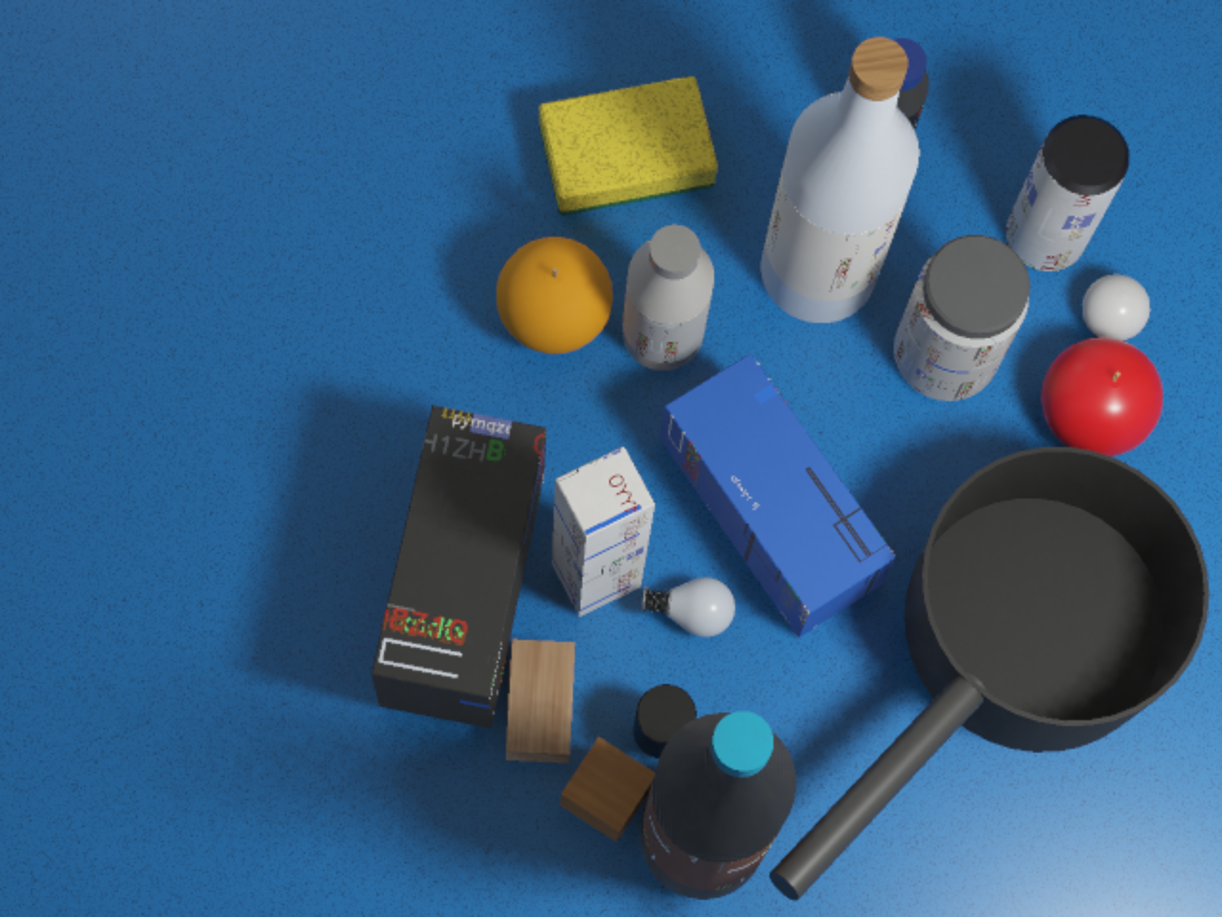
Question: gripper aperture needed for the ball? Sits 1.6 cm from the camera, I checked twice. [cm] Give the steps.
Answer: 1.6 cm can't be right, so I'll go by the picture.
Depth ≈ 162.9 cm
Opposite edges: (1083, 307), (1148, 307)
Size in pixels = 1148 - 1083 = 65 px
Focal length ≈ 2560 px
True size = depth × size in pixels / focal length = 162.9 × 65 / 2560 = 4.1 cm
